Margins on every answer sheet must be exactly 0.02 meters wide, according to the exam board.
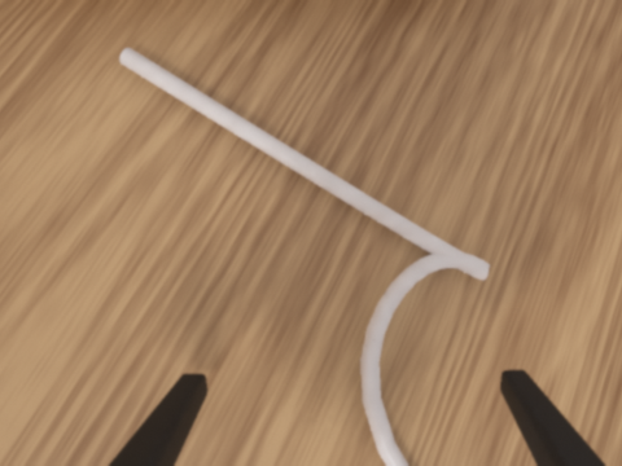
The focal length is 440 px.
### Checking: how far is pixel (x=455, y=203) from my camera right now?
around 0.164 meters

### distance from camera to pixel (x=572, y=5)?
around 0.192 meters

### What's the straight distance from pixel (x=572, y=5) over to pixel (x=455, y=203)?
around 0.116 meters

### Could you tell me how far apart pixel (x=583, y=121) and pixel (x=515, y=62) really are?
around 0.039 meters

